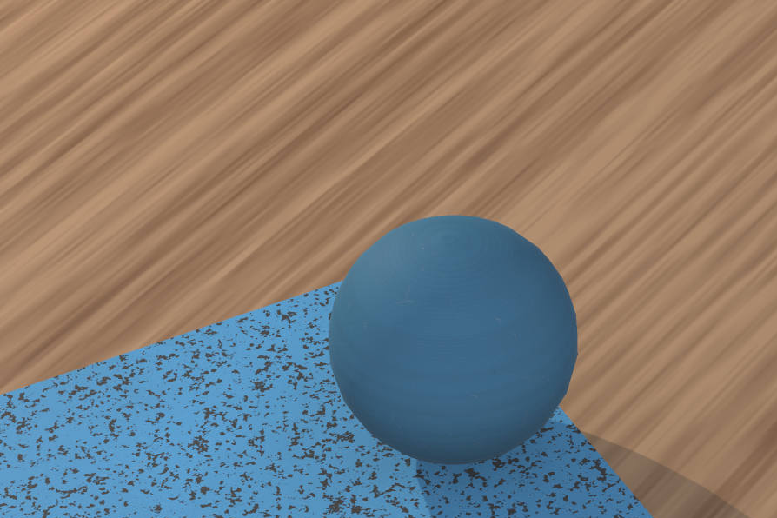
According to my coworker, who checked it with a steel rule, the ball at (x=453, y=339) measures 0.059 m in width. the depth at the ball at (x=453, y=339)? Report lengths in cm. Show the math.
Actual size = 5.9 cm (from the question)
Opposite edges: (328, 345), (576, 334)
Size in the image = √((576 − 328)² + (345 − 334)²) = 248 px
Focal length ≈ 3230 px
Distance = focal length × actual size / size in the image = 3230 × 5.9 / 248 = 76.8 cm
